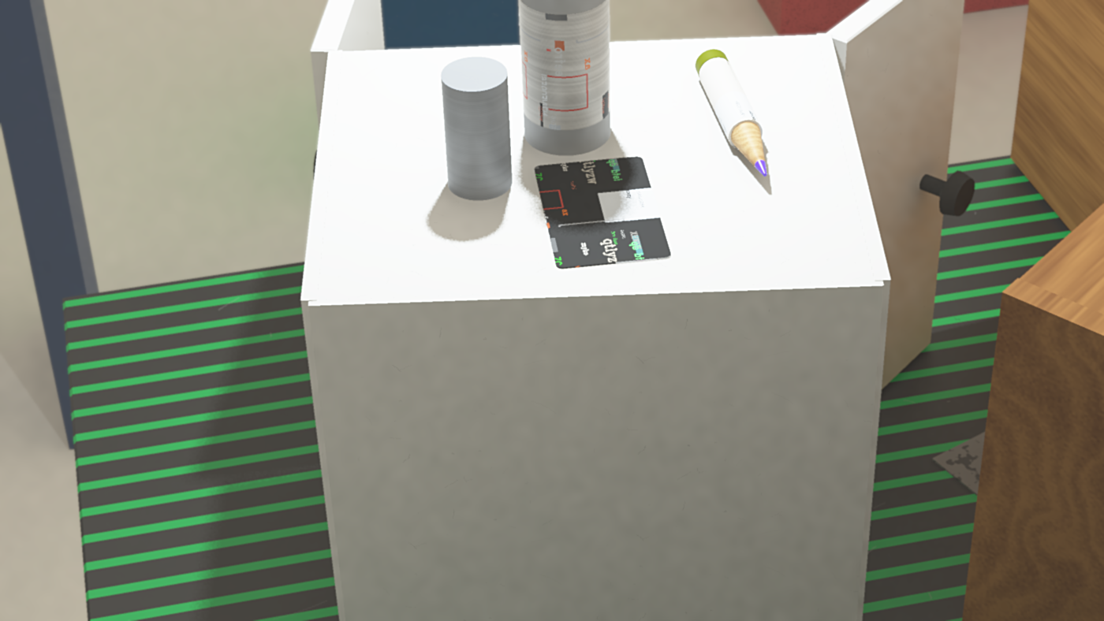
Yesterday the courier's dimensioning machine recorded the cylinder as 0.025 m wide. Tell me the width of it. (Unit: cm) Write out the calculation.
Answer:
True size ~ 2.5 cm (given)
Answer: 2.5 cm
